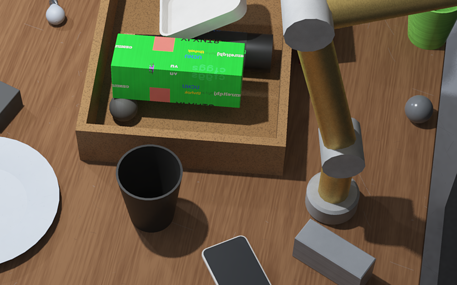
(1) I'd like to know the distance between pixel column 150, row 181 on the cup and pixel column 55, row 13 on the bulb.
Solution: Approximately 0.36 m.
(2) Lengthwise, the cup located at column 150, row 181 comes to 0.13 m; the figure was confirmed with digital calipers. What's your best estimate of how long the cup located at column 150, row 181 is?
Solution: 0.13 m.
